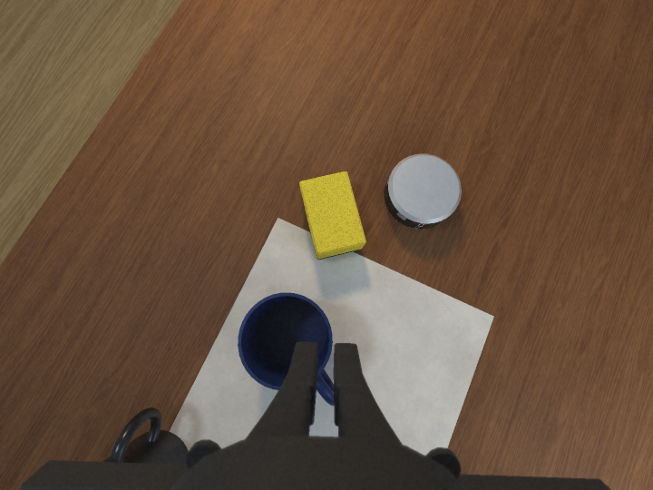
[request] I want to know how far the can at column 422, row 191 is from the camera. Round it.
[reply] 38 cm.
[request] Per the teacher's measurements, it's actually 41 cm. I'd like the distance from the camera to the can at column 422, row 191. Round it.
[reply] 41 cm.
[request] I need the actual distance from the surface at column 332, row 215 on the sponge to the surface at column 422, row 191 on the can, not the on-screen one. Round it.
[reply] 12 cm.
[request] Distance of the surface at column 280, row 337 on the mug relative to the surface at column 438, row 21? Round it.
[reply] 51 cm.
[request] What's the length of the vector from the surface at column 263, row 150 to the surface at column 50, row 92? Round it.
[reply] 140 cm.
